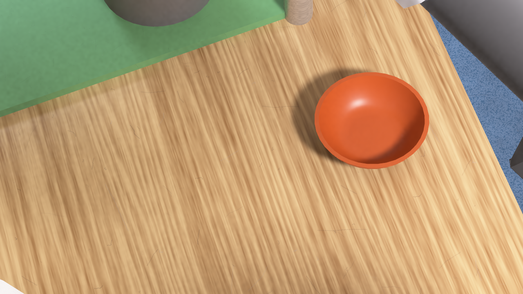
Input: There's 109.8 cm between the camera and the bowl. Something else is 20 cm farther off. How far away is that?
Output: 129.8 cm
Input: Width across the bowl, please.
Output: 7.7 cm
